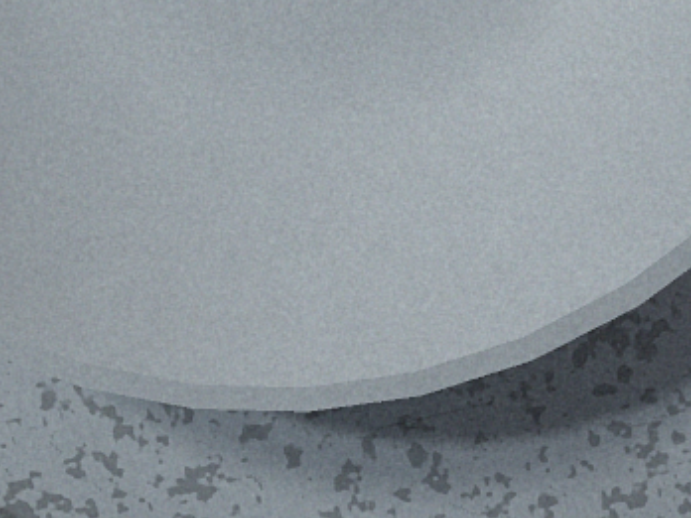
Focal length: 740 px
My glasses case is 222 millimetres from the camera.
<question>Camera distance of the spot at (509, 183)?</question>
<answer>98 millimetres</answer>
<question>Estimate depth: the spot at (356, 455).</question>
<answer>119 millimetres</answer>
